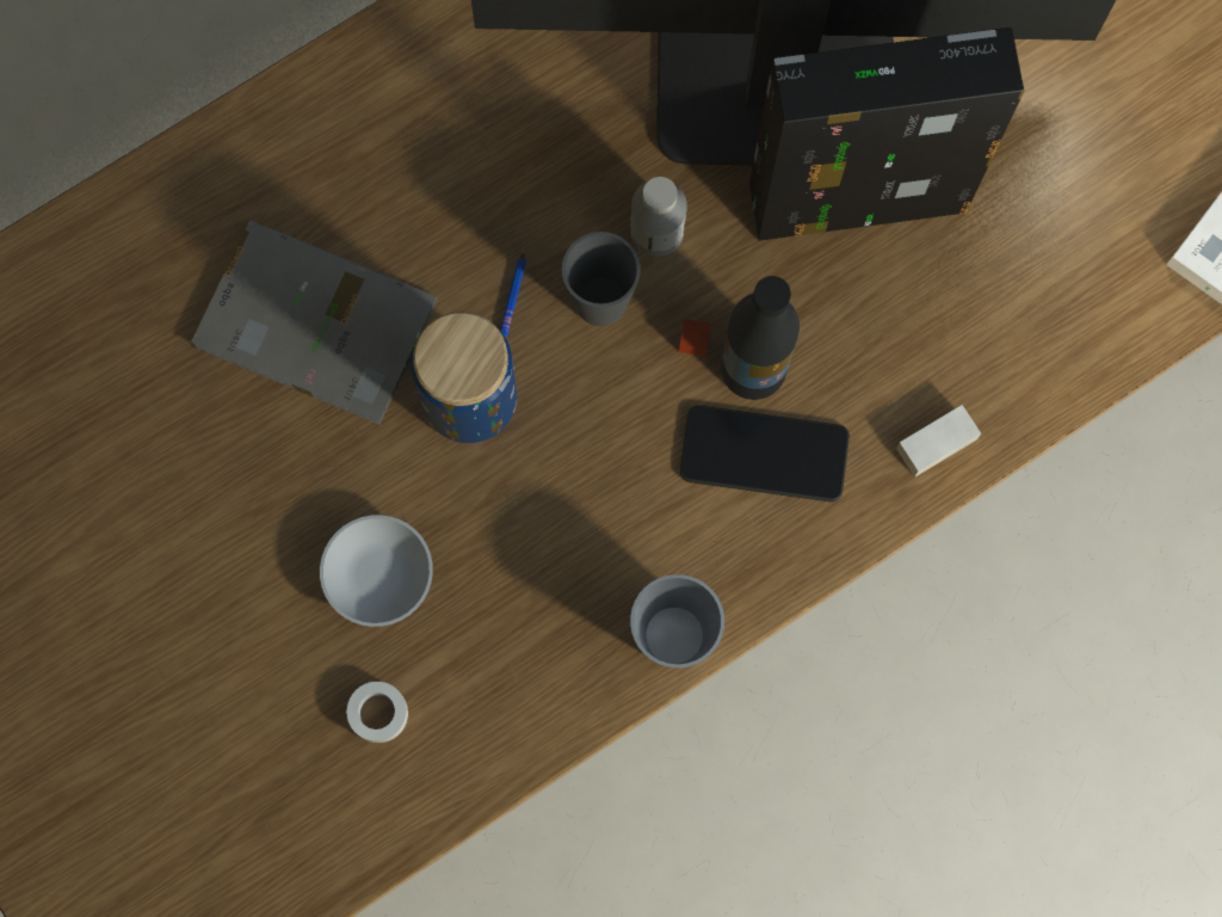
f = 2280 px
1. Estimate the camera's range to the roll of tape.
1.98 meters
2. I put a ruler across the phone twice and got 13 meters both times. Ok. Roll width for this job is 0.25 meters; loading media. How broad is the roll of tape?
0.05 meters
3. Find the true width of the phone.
That 13 meters doesn't fit this picture. I'd estimate 0.07 meters.
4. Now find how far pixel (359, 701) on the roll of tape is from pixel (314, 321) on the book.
0.35 meters
